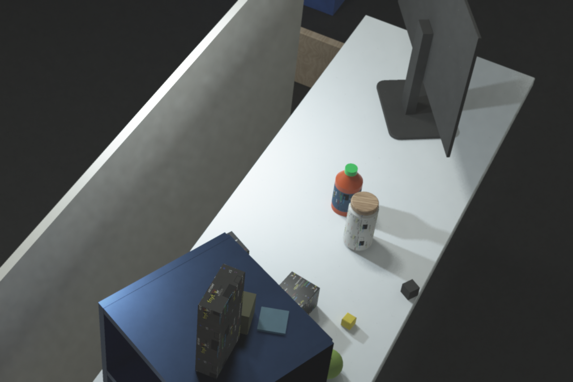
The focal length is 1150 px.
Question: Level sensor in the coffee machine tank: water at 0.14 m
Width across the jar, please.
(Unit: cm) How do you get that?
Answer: Depth: about 259.6 cm
Opposite edges: (346, 217), (375, 224)
Size in pixels = sqrt((375 - 346)^2 + (224 - 217)^2) = 30 px
Physical size = depth * size in pixels / focal length = 259.6 * 30 / 1150 = 6.8 cm
